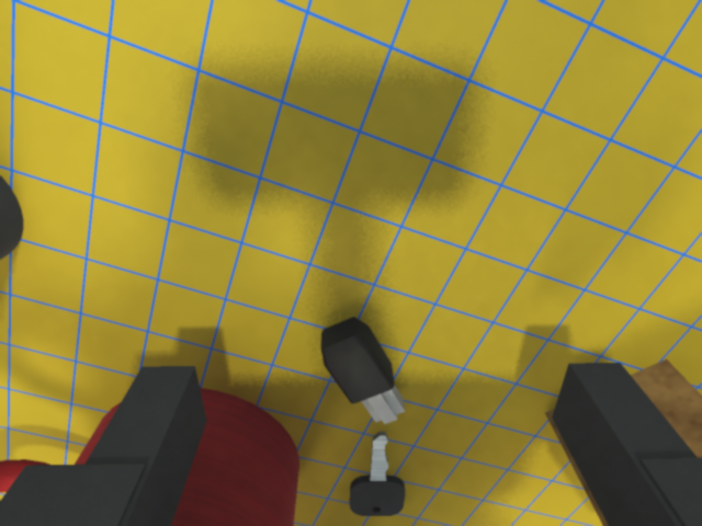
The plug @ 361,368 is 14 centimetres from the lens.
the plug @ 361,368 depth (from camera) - 14 centimetres
